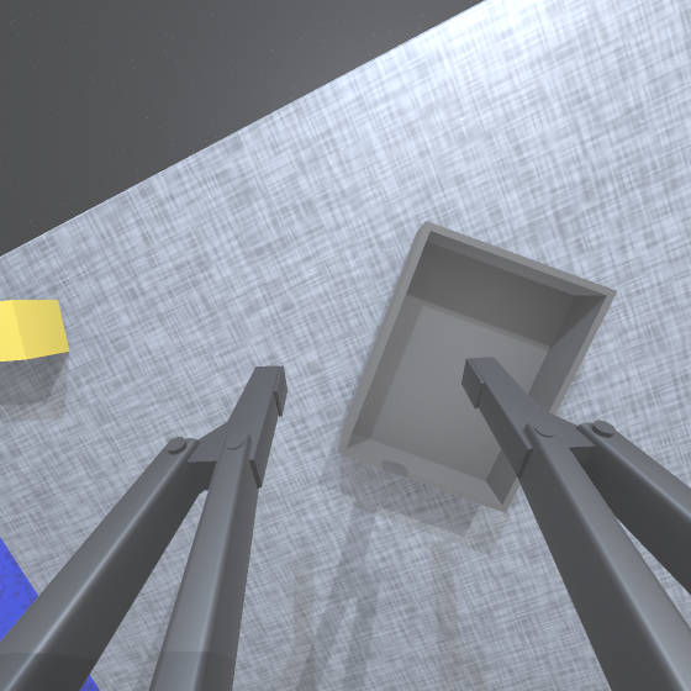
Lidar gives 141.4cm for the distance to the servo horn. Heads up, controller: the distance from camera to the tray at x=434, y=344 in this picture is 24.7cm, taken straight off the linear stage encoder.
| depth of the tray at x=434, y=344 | 24.7cm |
